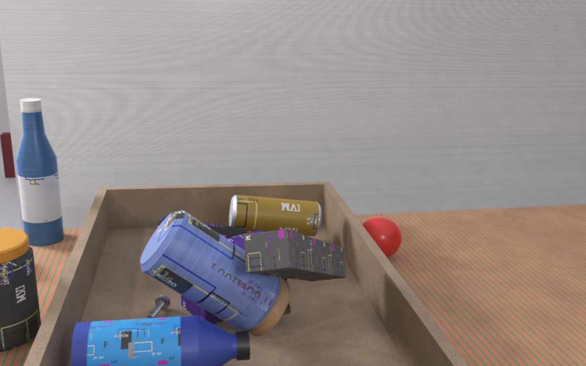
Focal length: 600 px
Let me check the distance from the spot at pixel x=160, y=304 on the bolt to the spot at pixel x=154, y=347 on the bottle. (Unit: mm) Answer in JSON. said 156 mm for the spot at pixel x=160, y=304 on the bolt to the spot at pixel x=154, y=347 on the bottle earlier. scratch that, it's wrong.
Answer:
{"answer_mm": 170}
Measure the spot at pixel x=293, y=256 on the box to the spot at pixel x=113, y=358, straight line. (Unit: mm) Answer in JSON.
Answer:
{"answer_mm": 203}
